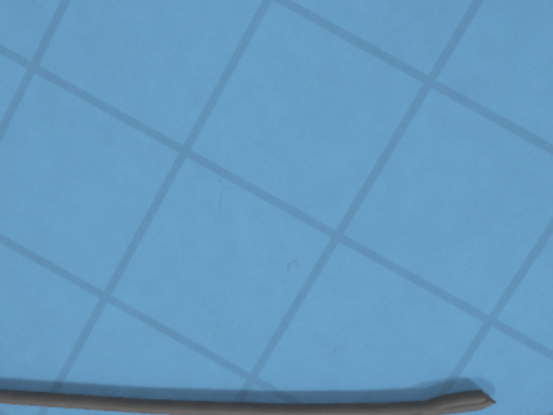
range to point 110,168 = 21 centimetres.
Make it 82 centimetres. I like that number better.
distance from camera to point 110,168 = 21 centimetres.
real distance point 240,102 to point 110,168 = 3 centimetres.
